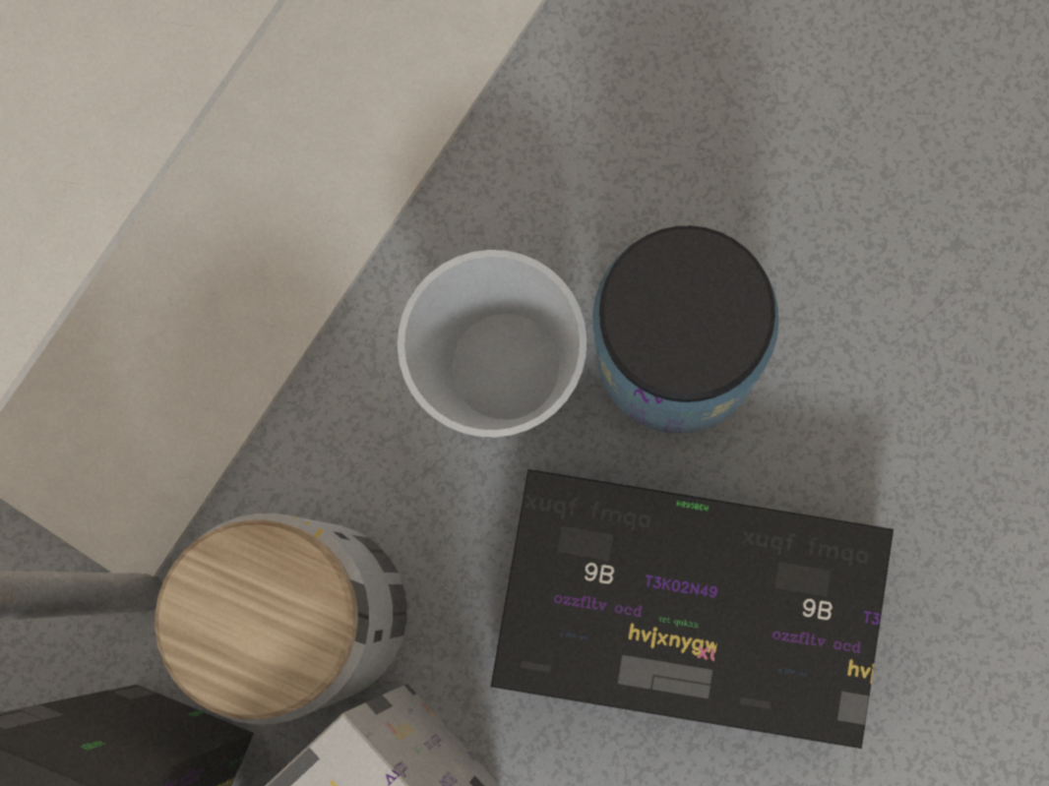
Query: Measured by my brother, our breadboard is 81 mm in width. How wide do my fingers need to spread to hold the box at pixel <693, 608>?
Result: 95 mm
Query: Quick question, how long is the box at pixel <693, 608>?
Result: 161 mm
